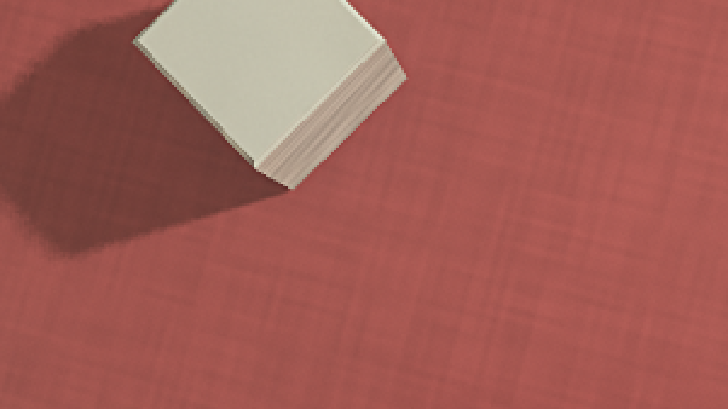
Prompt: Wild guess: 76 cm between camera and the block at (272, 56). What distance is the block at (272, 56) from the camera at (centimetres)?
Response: 17.7 cm

